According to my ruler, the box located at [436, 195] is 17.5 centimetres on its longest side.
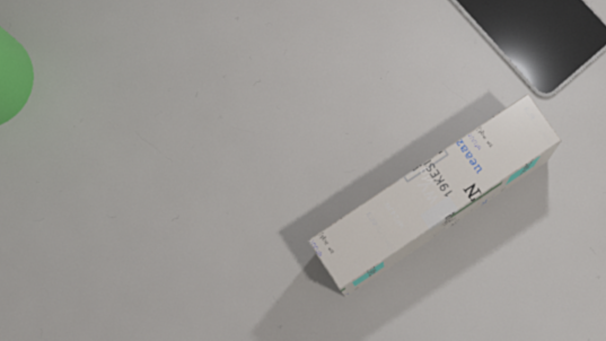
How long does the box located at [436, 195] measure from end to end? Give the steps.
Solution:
Real size = 17.5 cm (as stated)
No estimate is needed, so the answer is 17.5 cm.
